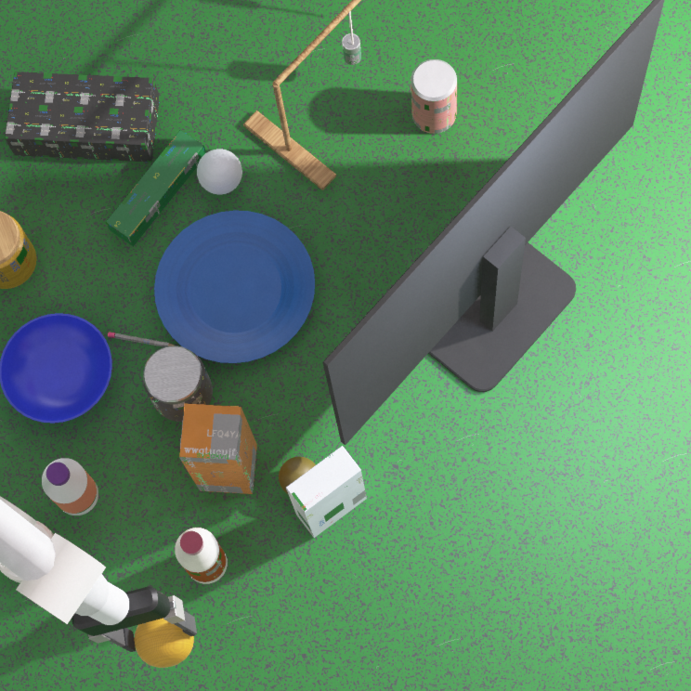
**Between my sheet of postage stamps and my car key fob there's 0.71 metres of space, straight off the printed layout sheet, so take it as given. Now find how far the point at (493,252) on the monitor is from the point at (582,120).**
Measured in 3D, the distance from the point at (493,252) on the monitor to the point at (582,120) is 0.2 metres.

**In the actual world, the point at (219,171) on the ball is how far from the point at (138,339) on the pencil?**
A string stretched from the point at (219,171) on the ball to the point at (138,339) on the pencil would measure 0.27 metres.

